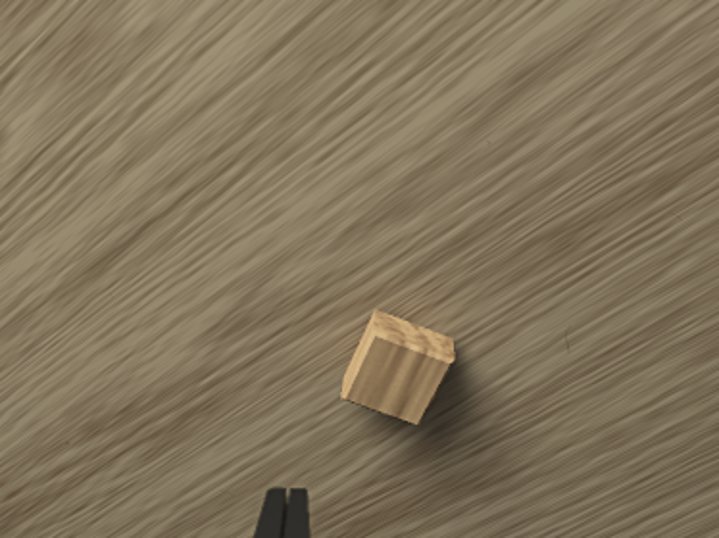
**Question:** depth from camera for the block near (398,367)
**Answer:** The depth is 23 centimetres.

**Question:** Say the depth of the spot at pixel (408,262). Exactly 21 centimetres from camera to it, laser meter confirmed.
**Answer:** The stated value is 21 centimetres.

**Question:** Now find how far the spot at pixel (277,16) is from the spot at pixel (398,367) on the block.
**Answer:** It comes to 10 centimetres.

